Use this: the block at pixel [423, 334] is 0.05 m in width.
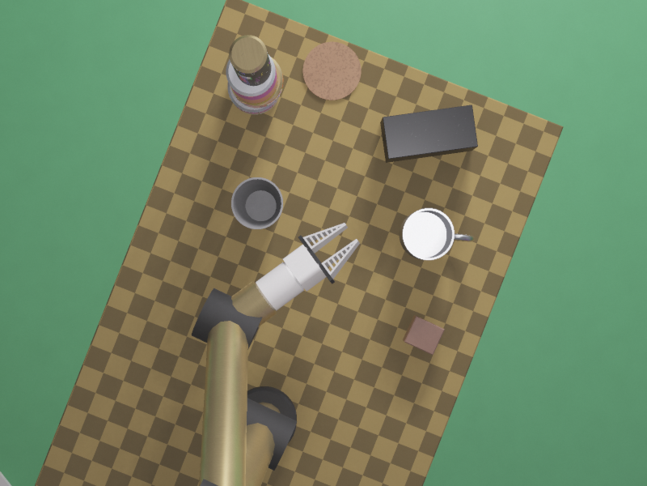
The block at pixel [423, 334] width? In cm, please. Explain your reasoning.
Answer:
Actual size ≈ 5.0 cm, as given
No estimate is needed, so the answer is 5.0 cm.
